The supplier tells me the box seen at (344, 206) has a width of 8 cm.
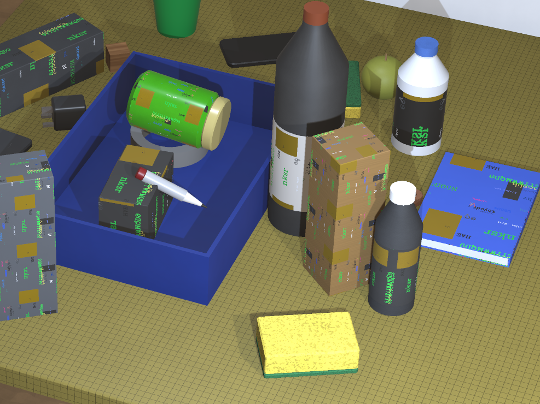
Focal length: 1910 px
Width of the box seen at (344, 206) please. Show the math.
Actual size = 8.0 cm (as stated)
No estimate is needed, so the answer is 8.0 cm.
